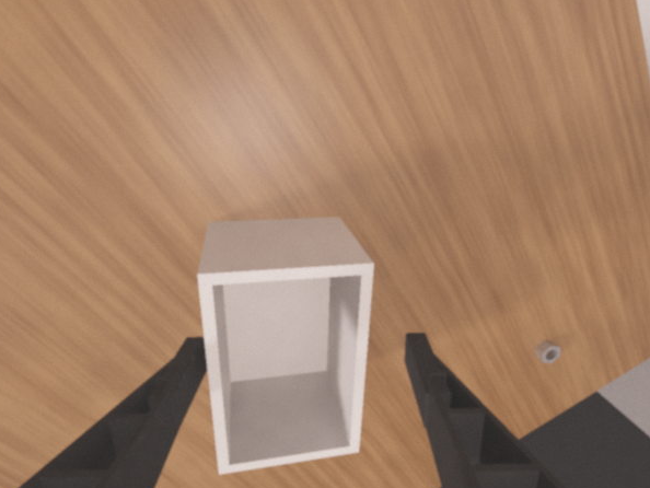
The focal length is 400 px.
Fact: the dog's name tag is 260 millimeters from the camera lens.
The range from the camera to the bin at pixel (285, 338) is 216 millimeters.
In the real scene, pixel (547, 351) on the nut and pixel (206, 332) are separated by 221 millimeters, point to point.
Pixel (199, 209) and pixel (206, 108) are 45 millimeters apart.
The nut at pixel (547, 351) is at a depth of 255 millimeters.
